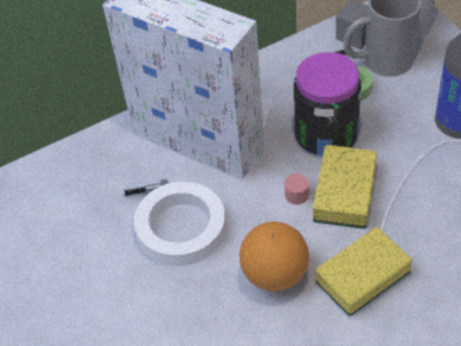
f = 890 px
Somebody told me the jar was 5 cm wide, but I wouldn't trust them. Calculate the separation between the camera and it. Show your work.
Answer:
True size ≈ 8.1 cm
Endpoints: (294, 104), (359, 104)
Size in the image = 359 − 294 = 65 px
Depth = focal length × true size / size in the image = 890 × 8.1 / 65 = 110.9 cm
